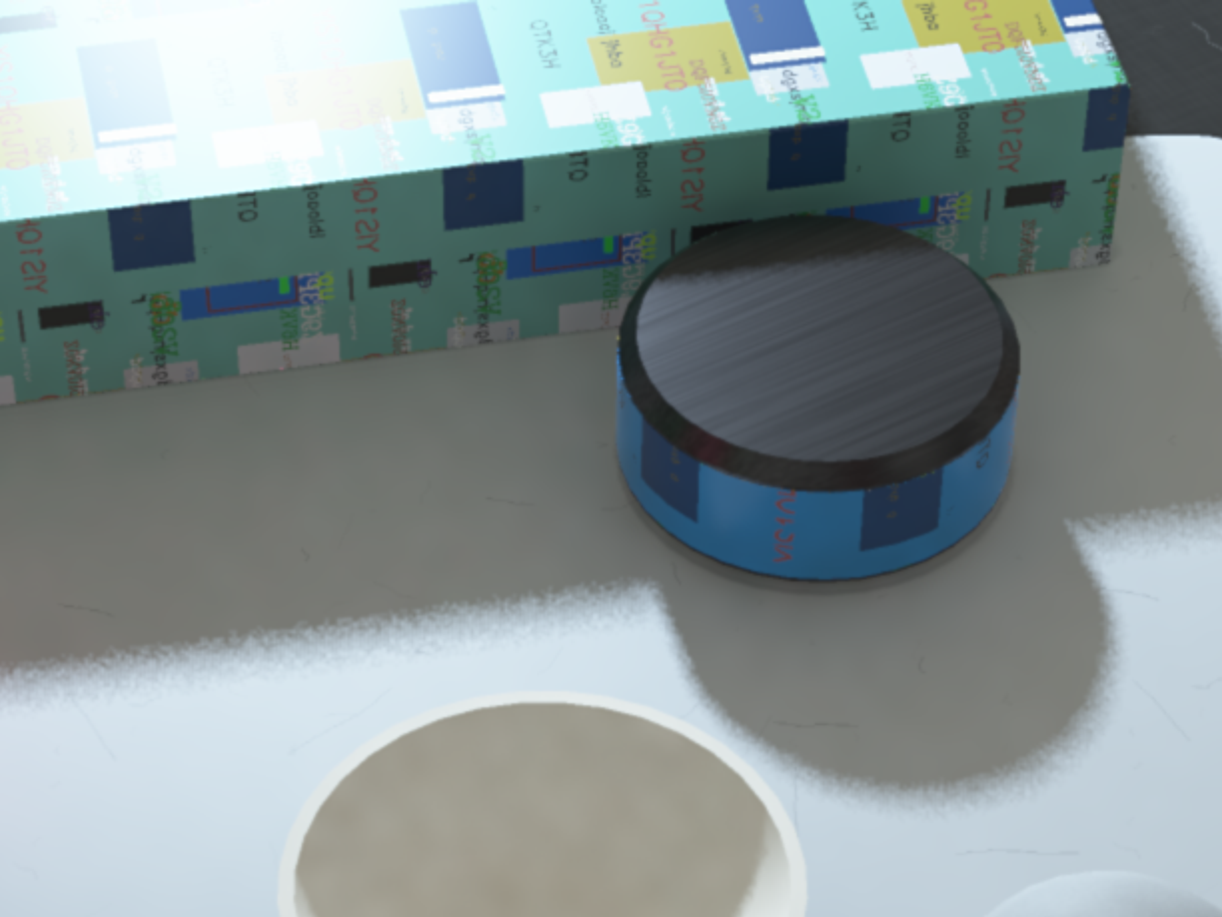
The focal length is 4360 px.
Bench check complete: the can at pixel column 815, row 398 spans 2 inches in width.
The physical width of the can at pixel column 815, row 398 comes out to 2 inches.
